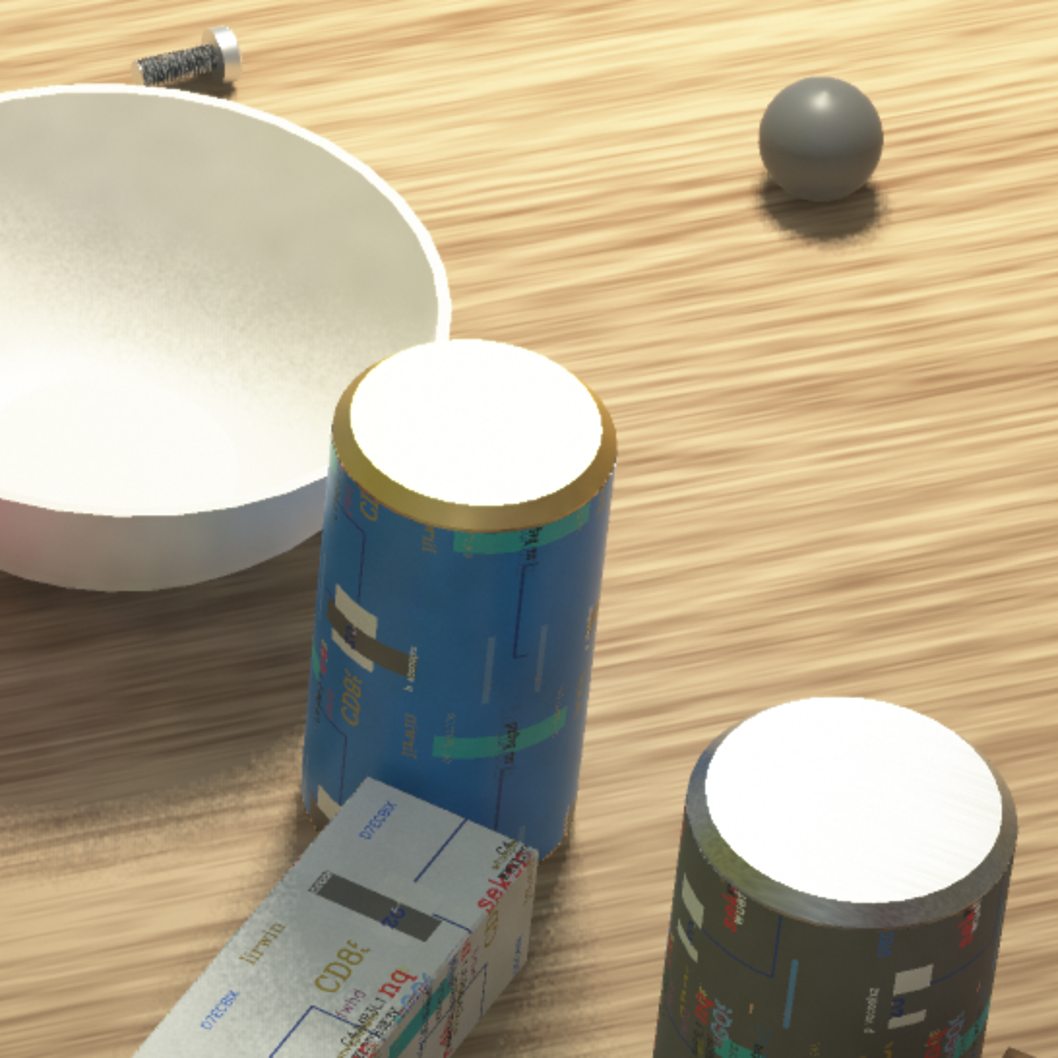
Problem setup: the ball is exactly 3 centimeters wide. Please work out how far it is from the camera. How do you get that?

Physical size ~ 3.0 cm (as stated)
Edges: (777, 182), (863, 95)
Size in pixels = sqrt((863 - 777)**2 + (182 - 95)**2) = 122 px
Focal length ~ 8520 px
Depth = focal length * physical size / size in pixels = 8520 * 3.0 / 122 = 209.5 cm
